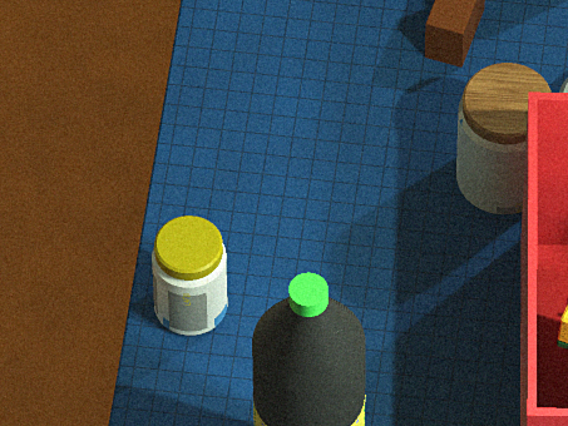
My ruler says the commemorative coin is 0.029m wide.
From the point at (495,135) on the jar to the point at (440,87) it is 0.18m.
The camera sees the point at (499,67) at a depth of 4.79m.
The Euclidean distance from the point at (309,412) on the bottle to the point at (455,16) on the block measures 0.51m.
